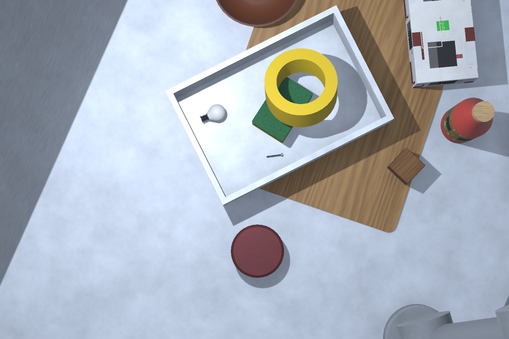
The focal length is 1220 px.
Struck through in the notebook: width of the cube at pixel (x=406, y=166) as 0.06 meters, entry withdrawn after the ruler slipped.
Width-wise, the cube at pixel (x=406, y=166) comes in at 0.04 meters.
